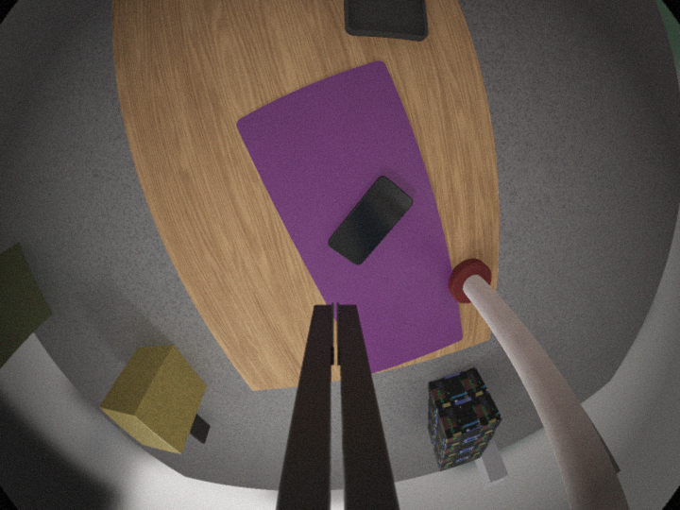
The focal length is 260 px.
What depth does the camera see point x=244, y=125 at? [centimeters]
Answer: 32.7
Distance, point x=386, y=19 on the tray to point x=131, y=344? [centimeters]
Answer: 233.4
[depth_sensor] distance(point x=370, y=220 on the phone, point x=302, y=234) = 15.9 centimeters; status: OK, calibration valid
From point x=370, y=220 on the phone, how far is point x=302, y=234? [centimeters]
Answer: 15.9
